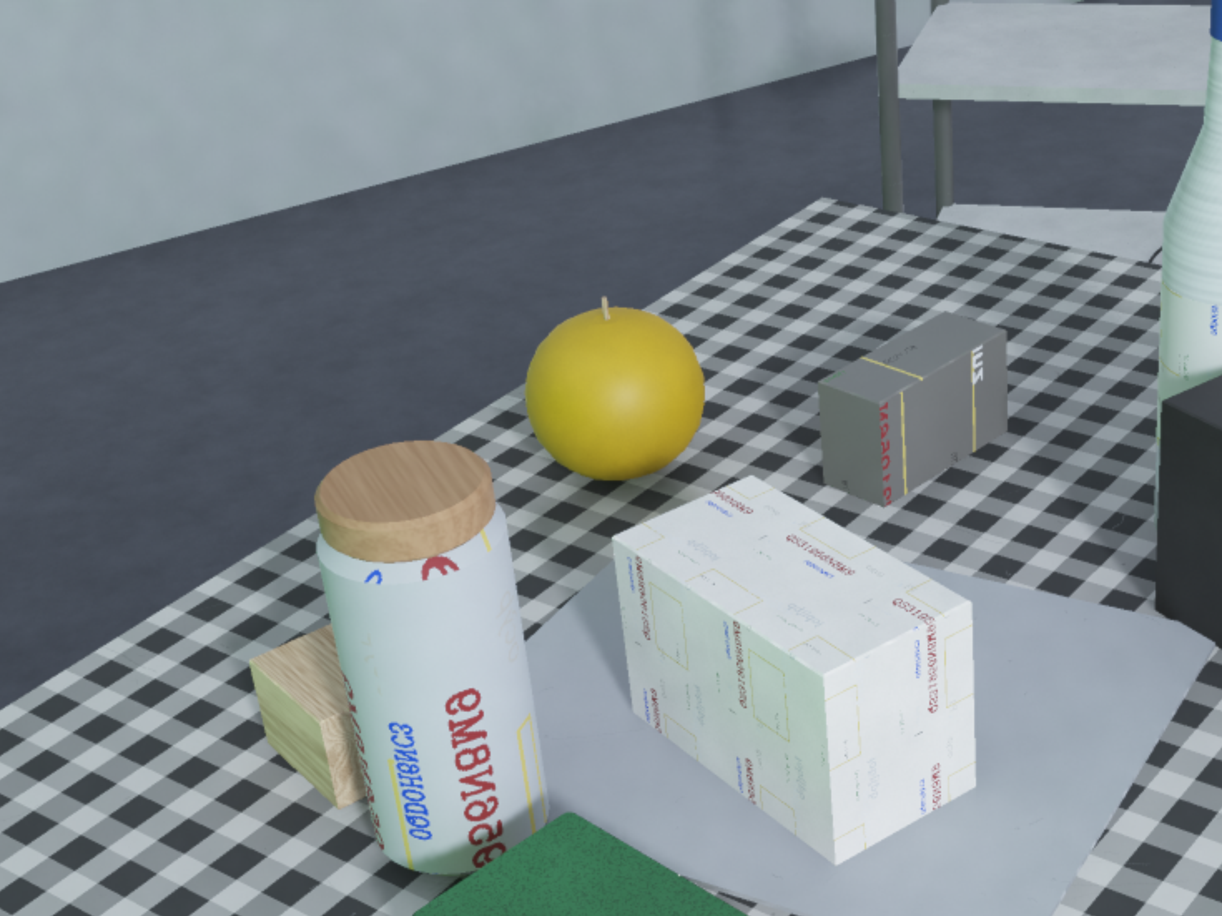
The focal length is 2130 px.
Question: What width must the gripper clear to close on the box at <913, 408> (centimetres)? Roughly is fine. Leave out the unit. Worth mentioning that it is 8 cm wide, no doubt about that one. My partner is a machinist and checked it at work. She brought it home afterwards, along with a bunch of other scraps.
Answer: 8

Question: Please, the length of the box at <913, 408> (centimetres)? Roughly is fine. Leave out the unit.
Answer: 13

